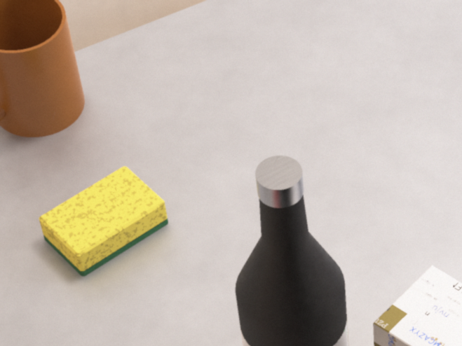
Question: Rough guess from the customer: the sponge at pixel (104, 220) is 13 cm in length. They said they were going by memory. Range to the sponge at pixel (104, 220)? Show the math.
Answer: Real span ≈ 9.6 cm
Edge pixels: (55, 250), (152, 190)
Apparent span = √((152 - 55)² + (250 - 190)²) = 114 px
Focal length ≈ 1650 px
Depth = focal length · real span / apparent span = 1650 · 9.6 / 114 = 138.9 cm
